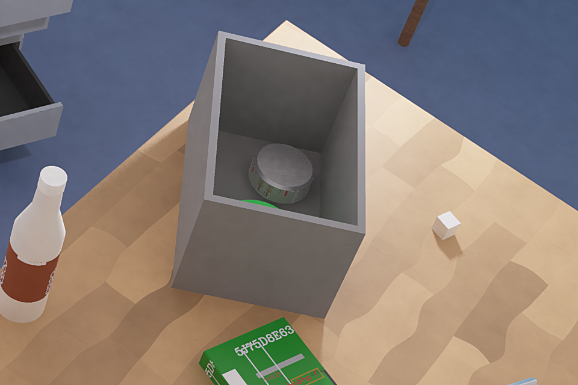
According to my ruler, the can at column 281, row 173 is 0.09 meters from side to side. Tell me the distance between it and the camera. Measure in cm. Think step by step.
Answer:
Actual size = 9.0 cm, as given
Endpoints: (251, 162), (310, 185)
Size in the image = √((310 - 251)² + (185 - 162)²) = 63 px
Focal length ≈ 1690 px
Depth = focal length · actual size / size in the image = 1690 · 9.0 / 63 = 241.4 cm
